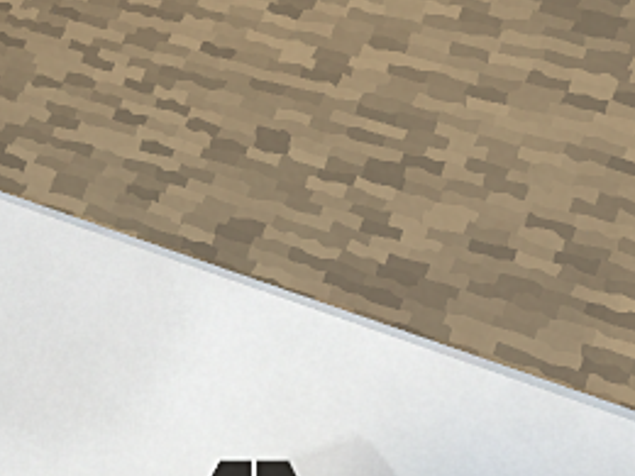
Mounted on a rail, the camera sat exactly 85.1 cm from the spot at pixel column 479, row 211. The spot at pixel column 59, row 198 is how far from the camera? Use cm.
The camera depth at the spot at pixel column 59, row 198 is 96.4 cm.

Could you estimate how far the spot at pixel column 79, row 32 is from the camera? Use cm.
In camera coordinates, the spot at pixel column 79, row 32 has a depth of 101.3 cm.

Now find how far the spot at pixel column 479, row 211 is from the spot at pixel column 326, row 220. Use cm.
From the spot at pixel column 326, row 220 to the spot at pixel column 479, row 211 it is 13.1 cm.

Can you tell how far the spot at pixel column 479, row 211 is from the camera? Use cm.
The camera depth at the spot at pixel column 479, row 211 is 85.1 cm.

